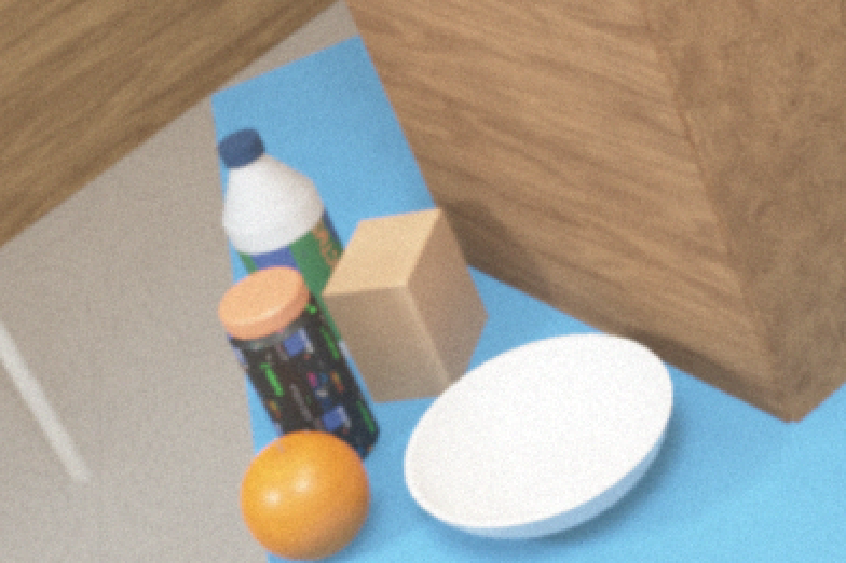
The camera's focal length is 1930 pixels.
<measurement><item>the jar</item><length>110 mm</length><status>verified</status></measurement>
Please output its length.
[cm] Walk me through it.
Actual span = 11.0 cm (your figure)
So the length is 11.0 cm.
